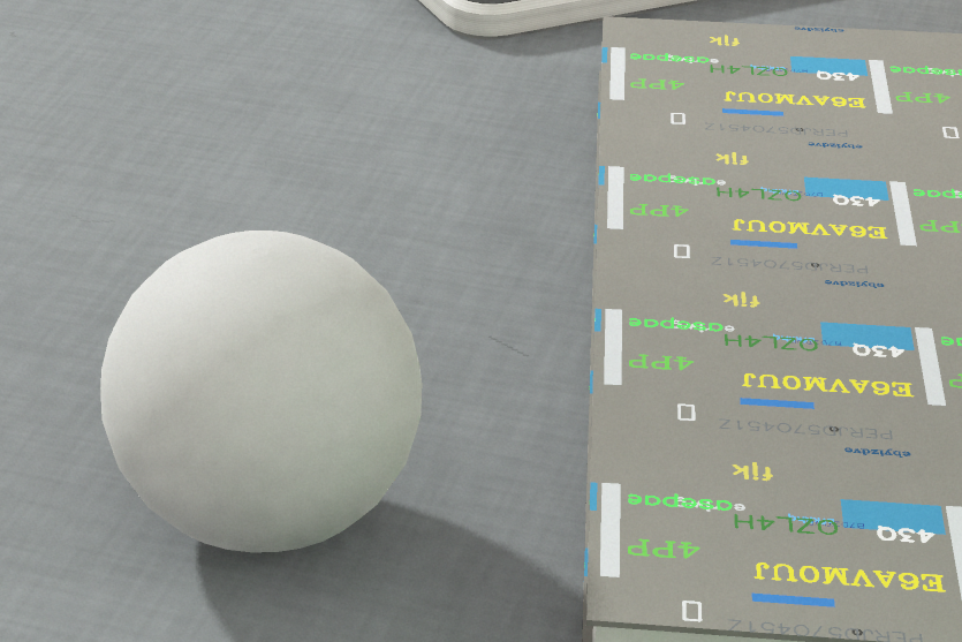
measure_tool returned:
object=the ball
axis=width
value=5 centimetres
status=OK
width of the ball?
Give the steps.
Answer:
Actual size ≈ 5.0 cm (your figure)
There's nothing to calculate: the width is 5.0 cm.
